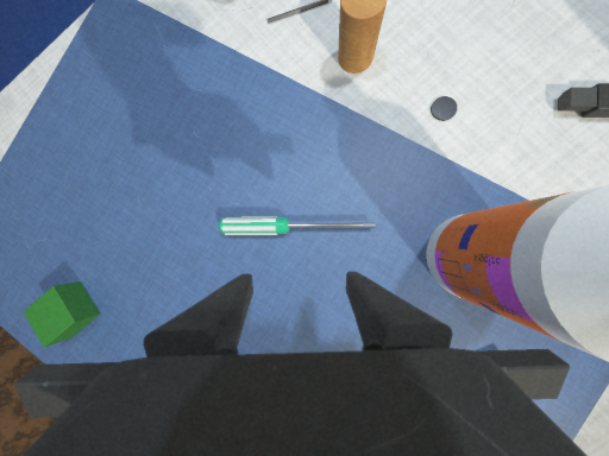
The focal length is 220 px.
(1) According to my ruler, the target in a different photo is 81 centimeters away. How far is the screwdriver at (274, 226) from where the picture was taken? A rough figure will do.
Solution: 18 centimeters
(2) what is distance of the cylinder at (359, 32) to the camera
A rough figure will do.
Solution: 16 centimeters
